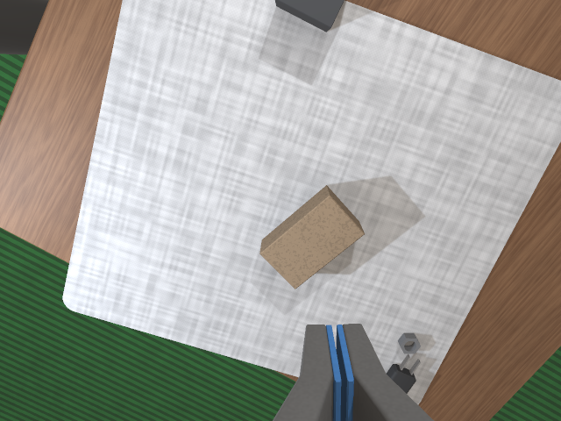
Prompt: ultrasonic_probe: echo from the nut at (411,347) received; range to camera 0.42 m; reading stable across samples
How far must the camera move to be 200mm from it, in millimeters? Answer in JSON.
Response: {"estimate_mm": 220}

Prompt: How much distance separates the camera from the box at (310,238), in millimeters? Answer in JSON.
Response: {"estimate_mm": 357}

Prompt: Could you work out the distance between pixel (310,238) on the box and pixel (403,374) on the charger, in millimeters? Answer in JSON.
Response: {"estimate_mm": 173}

